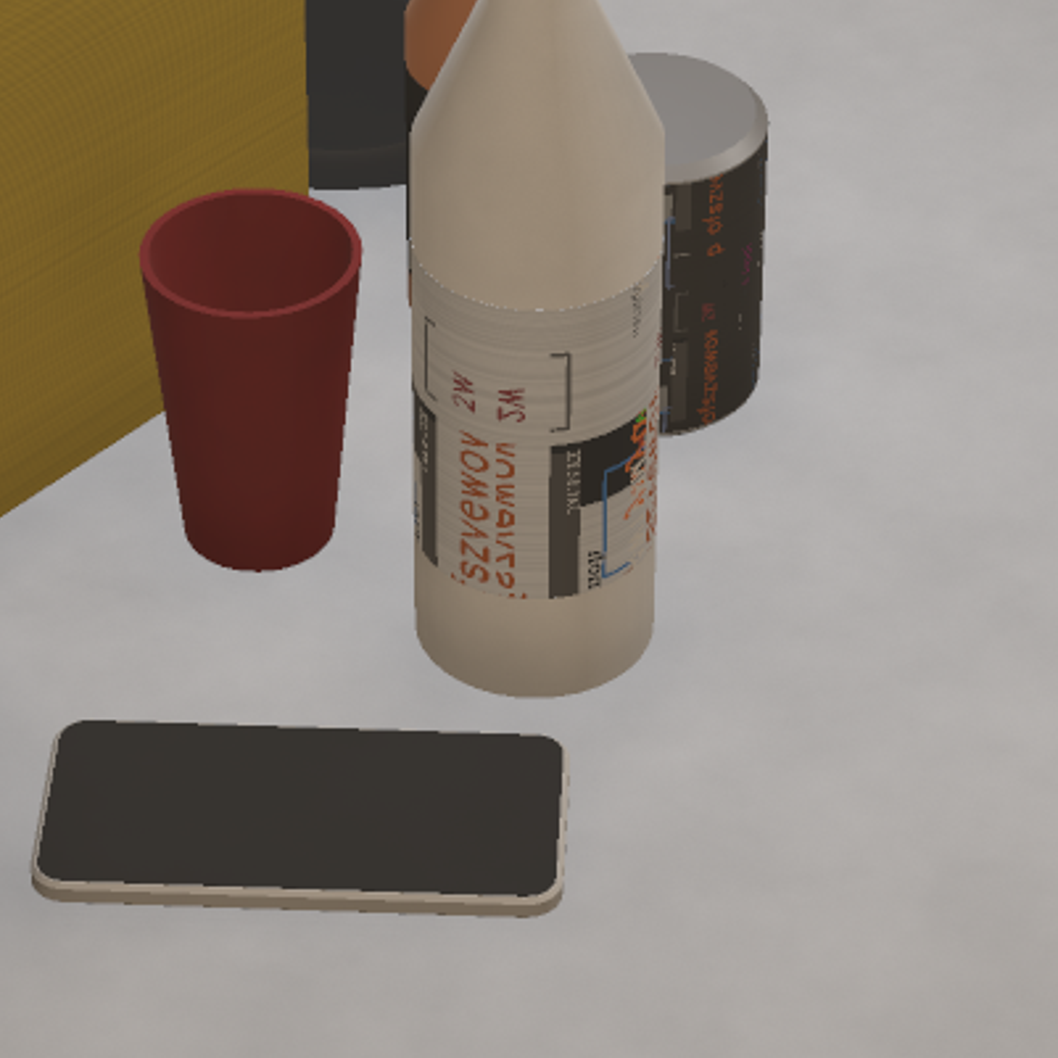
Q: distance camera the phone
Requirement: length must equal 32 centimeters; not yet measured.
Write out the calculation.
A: Actual span ≈ 15.9 cm
Opposite edges: (39, 809), (567, 827)
Apparent span = sqrt((567 - 39)^2 + (827 - 809)^2) = 528 px
Focal length ≈ 5200 px
Depth = focal length * actual span / apparent span = 5200 * 15.9 / 528 = 156.6 cm
